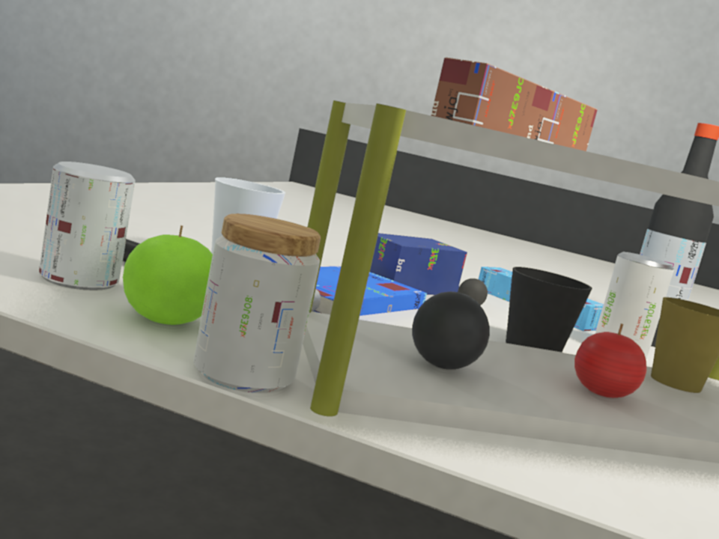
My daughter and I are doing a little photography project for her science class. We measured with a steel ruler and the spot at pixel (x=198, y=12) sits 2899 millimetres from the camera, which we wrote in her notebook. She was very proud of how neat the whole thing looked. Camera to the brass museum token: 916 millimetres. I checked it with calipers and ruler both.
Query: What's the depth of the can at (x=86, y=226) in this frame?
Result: 623 millimetres
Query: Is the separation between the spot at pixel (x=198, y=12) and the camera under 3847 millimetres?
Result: yes
